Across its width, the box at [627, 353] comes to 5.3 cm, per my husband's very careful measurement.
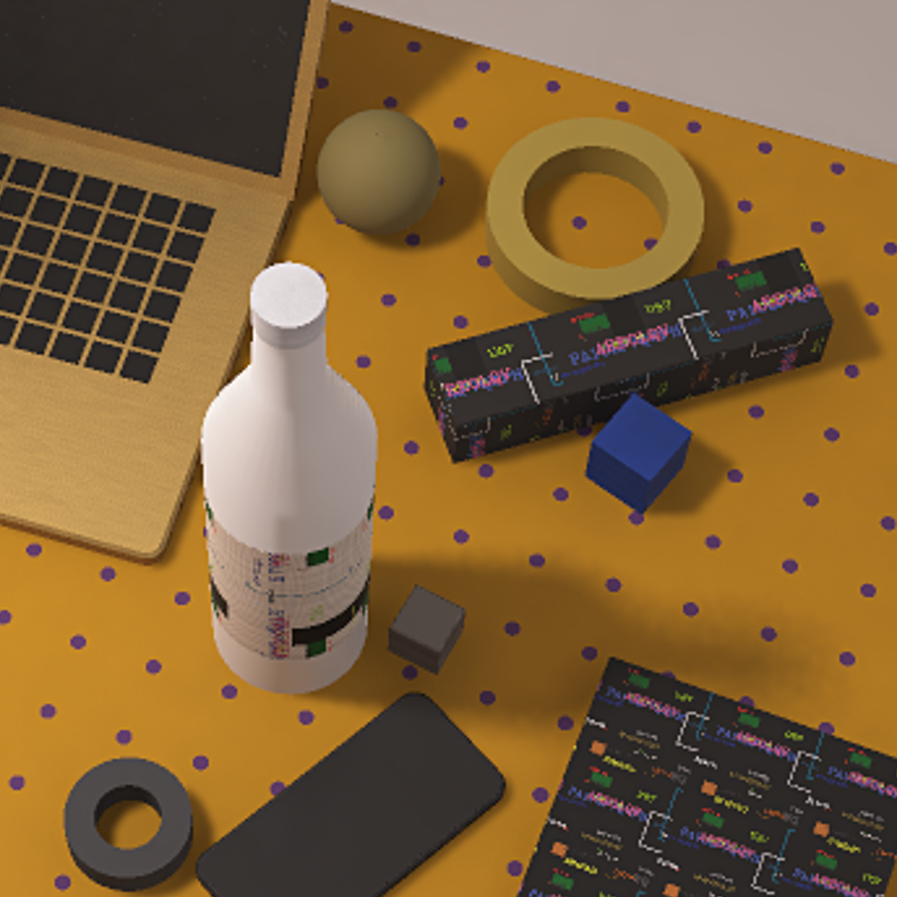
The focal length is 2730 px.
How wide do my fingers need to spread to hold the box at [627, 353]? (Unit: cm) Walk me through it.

True size = 5.3 cm (as stated)
So the width is 5.3 cm.
